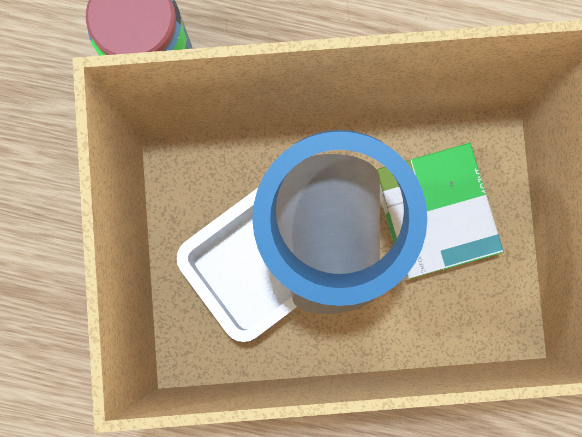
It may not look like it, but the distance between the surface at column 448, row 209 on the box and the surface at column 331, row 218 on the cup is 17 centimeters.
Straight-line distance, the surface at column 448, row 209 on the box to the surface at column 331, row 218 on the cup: 17 centimeters.
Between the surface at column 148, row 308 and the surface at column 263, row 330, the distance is 11 centimeters.
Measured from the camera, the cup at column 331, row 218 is 73 centimeters away.
